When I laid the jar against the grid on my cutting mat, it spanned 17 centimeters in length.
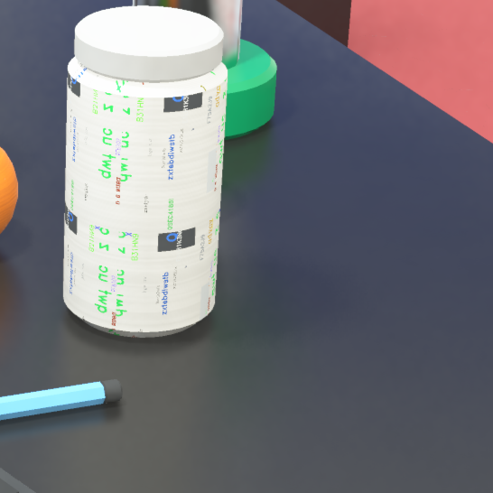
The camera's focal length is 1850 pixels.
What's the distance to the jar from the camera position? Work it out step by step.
True size = 17.0 cm (as stated)
Edge pixels: (137, 337), (150, 7)
Size in pixels = √((150 - 137)² + (337 - 7)²) = 330 px
Distance from the camera = focal length · true size / size in pixels = 1850 · 17.0 / 330 = 95.3 cm
